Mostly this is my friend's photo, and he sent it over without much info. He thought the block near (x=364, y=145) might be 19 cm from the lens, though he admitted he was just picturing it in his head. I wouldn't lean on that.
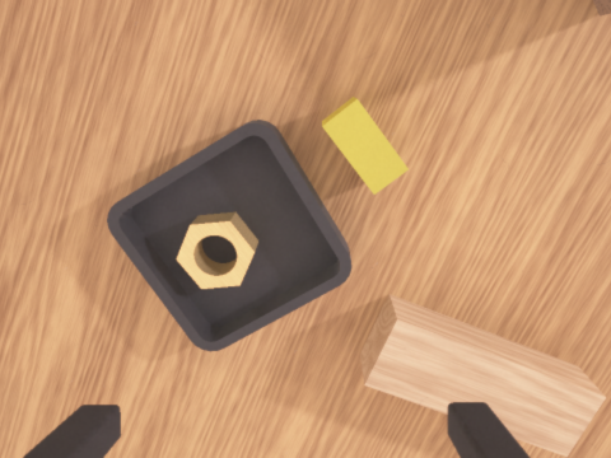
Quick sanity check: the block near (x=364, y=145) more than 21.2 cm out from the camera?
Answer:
yes
